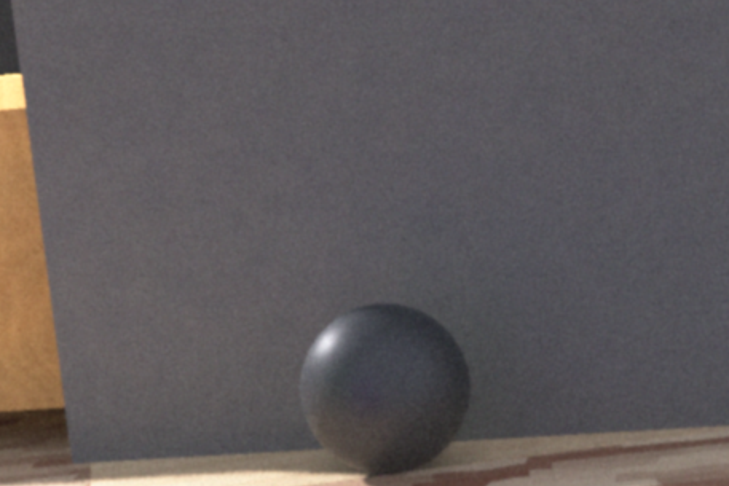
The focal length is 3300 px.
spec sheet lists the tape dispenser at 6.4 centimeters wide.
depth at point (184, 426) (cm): 118.3
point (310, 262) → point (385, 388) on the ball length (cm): 9.7
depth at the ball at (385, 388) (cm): 107.3
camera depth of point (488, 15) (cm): 112.2
